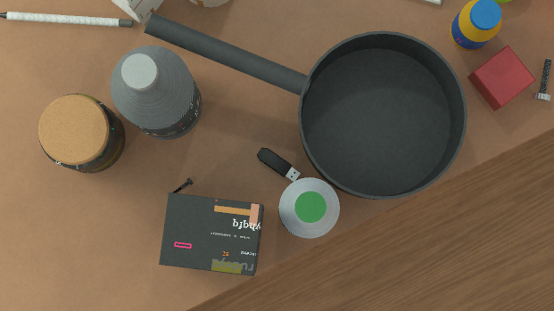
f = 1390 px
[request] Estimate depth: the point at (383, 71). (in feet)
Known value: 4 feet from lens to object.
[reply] 4 feet
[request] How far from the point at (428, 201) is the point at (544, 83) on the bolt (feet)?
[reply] 1.8 feet
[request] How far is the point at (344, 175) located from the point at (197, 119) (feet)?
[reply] 0.4 feet
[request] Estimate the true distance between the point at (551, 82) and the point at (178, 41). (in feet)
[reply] 1.1 feet
